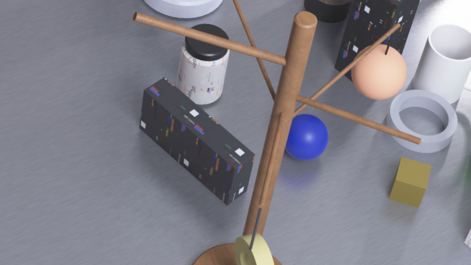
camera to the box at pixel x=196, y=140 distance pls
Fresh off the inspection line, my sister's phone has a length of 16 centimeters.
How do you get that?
Real size ≈ 19.2 cm
Edge pixels: (143, 93), (248, 186)
Size in pixels = √((248 − 143)² + (186 − 93)²) = 140 px
Focal length ≈ 1280 px
Depth = focal length × real size / size in pixels = 1280 × 19.2 / 140 = 175.5 cm
